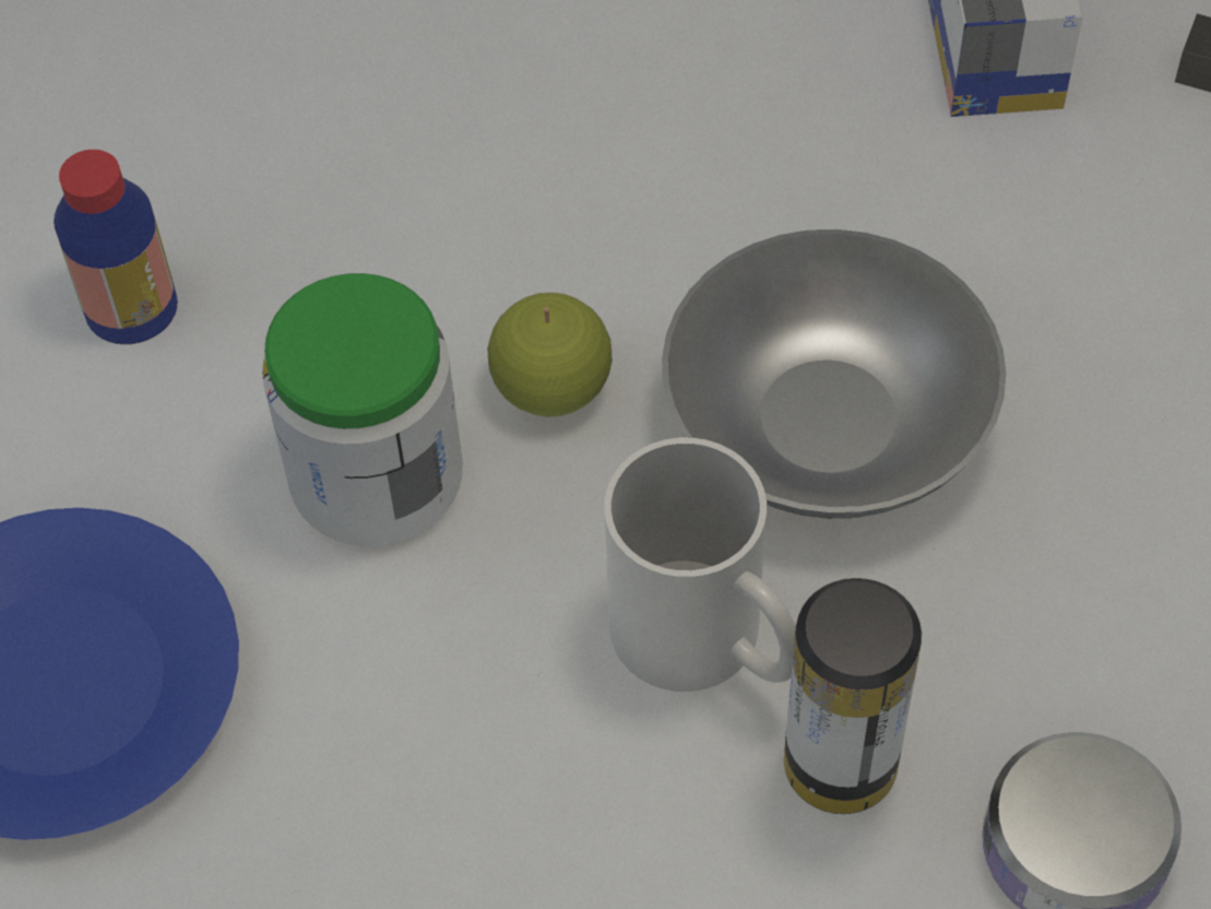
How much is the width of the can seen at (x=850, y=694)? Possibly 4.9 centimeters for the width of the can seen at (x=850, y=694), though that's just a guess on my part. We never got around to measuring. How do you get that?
Distance from the camera ≈ 105.4 cm
Edge pixels: (789, 690), (910, 701)
Size in pixels = √((910 - 789)² + (701 - 690)²) = 121 px
Focal length ≈ 2460 px
Actual size = distance from the camera · size in pixels / focal length = 105.4 · 121 / 2460 = 5.2 cm
